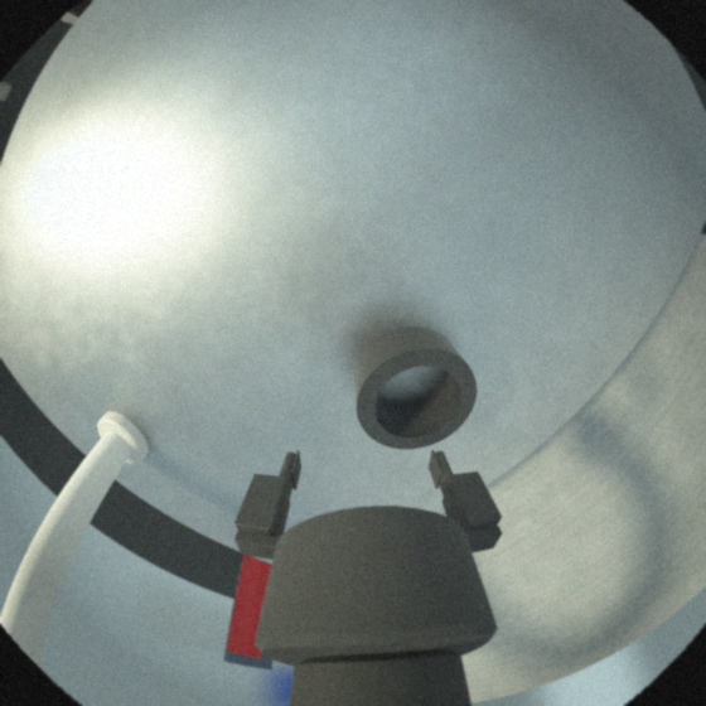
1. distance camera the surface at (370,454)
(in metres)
~0.316 m
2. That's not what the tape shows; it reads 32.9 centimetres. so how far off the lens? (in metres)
0.329 m
